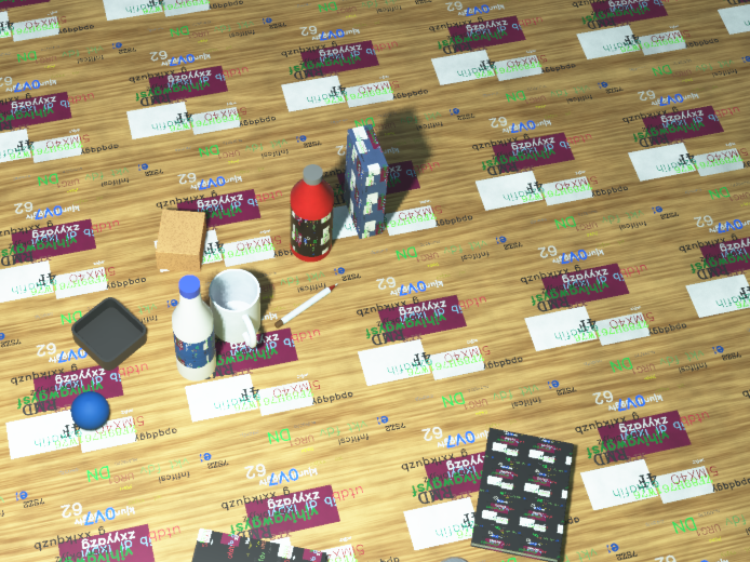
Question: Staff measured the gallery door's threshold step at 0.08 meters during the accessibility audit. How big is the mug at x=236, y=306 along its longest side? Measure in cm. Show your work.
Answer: Depth ≈ 241.8 cm
Opposite edges: (234, 269), (234, 343)
Size in the image = 343 - 269 = 74 px
Focal length ≈ 1580 px
Actual size = depth · size in the image / focal length = 241.8 · 74 / 1580 = 11.3 cm
